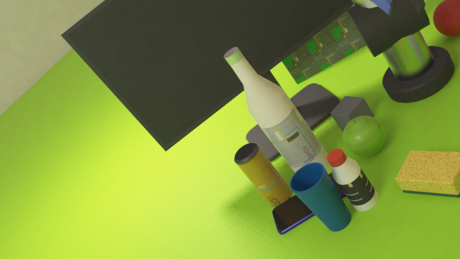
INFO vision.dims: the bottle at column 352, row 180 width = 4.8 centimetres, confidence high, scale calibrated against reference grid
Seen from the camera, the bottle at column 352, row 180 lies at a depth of 94.7 centimetres.
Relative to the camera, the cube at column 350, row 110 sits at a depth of 114.5 centimetres.
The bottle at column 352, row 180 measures 4.8 centimetres across.
